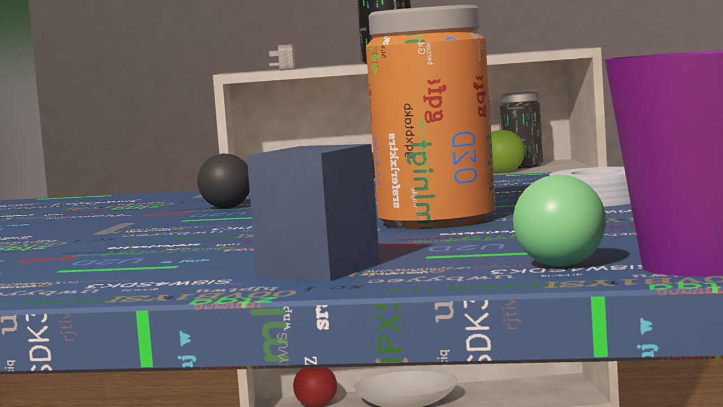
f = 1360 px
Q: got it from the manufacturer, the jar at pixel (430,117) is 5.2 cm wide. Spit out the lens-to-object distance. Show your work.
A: True size = 5.2 cm, as given
Opposite edges: (371, 121), (489, 113)
Size in the image = sqrt((489 - 371)^2 + (121 - 113)^2) = 118 px
Depth = focal length * true size / size in the image = 1360 * 5.2 / 118 = 59.9 cm
